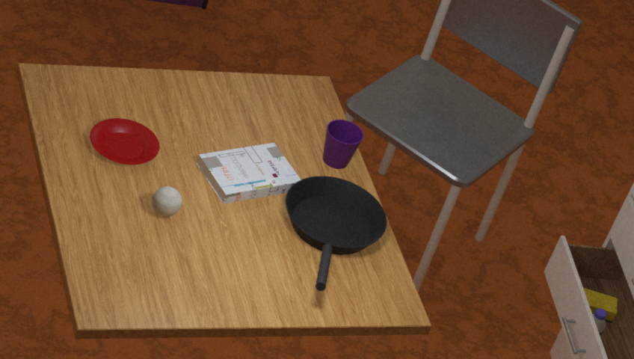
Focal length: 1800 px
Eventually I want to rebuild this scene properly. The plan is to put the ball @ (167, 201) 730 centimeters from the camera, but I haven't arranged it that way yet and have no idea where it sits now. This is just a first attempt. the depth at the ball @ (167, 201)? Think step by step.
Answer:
True size ≈ 6.4 cm
Edge pixels: (152, 201), (181, 201)
Size in pixels = 181 - 152 = 29 px
Depth = focal length · true size / size in pixels = 1800 · 6.4 / 29 = 397.2 cm
